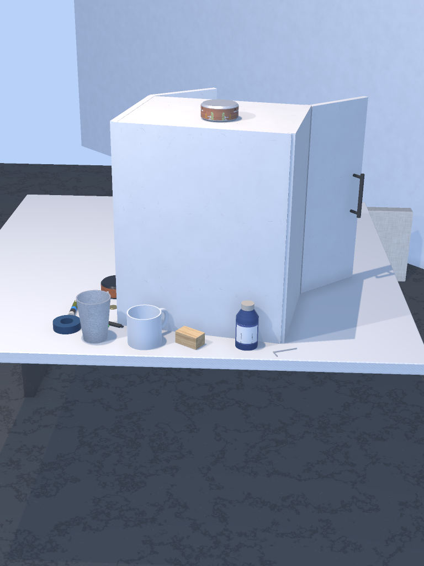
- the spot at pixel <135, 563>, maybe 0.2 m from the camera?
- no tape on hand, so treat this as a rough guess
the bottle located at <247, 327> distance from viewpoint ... 1.9 m
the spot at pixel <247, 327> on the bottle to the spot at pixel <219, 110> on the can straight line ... 0.49 m
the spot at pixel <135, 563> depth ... 2.56 m
